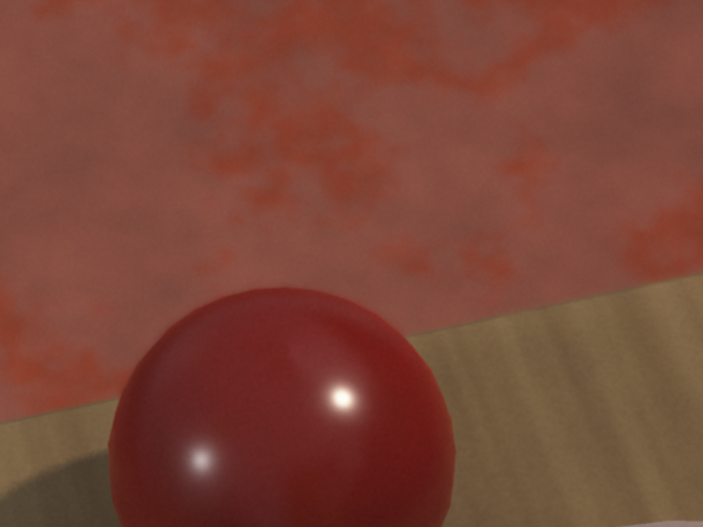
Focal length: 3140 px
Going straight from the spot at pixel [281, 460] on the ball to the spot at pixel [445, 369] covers 2.5 inches.
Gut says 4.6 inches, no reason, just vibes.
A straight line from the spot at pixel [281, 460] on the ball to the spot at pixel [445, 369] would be 2.5 inches long.
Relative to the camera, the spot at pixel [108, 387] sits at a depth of 55.4 inches.
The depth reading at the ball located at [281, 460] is 14.4 inches.
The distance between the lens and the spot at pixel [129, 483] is 14.8 inches.
